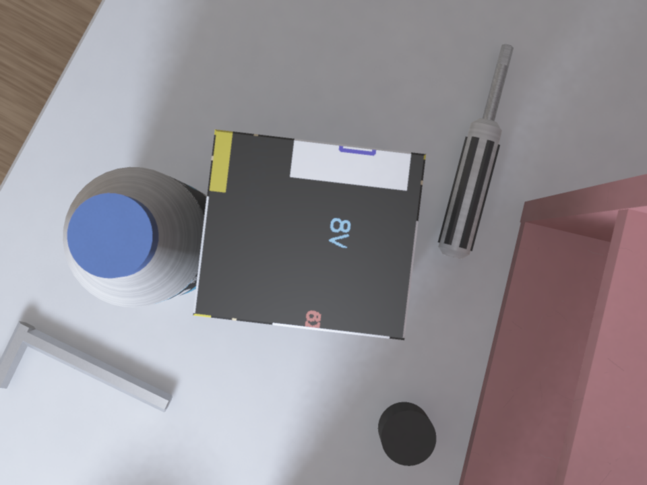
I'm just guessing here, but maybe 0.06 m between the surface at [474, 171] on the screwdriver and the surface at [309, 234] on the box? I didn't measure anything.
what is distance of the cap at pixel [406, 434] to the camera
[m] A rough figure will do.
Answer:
0.45
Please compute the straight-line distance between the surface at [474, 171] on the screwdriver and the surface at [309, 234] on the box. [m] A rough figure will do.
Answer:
0.13
